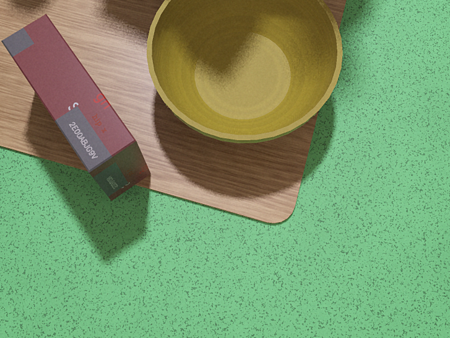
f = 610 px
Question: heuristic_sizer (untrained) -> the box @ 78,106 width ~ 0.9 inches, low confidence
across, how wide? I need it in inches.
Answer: approx. 1.1 inches

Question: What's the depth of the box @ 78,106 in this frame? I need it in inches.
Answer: approx. 12.6 inches

